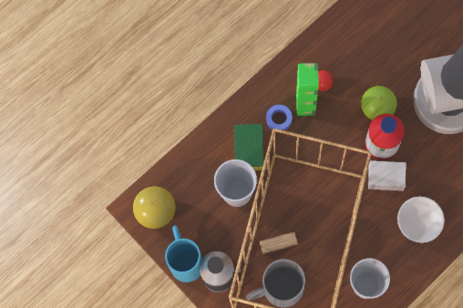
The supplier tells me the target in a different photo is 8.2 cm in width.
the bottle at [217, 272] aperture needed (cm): 6
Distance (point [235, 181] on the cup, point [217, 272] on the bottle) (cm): 25
